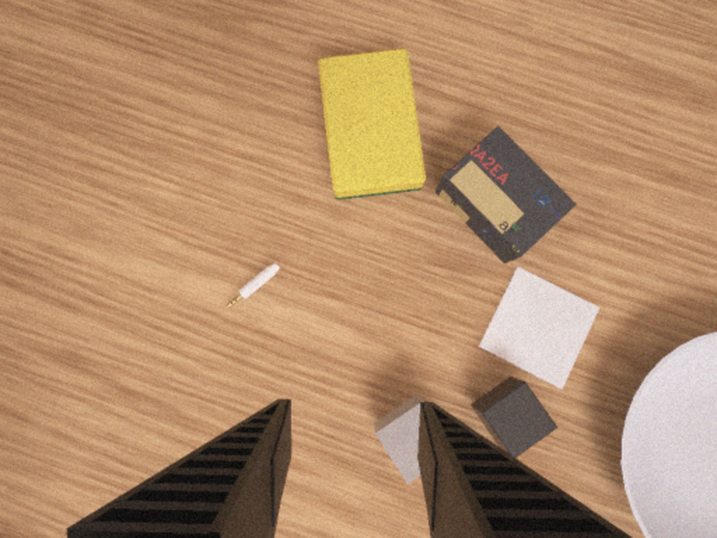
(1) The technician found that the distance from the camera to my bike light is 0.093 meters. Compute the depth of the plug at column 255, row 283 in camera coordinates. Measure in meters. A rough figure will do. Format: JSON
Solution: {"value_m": 0.36}
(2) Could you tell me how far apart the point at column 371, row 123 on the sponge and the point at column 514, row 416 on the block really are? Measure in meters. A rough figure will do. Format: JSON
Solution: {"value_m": 0.22}
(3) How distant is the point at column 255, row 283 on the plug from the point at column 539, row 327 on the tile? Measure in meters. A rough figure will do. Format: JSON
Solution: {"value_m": 0.21}
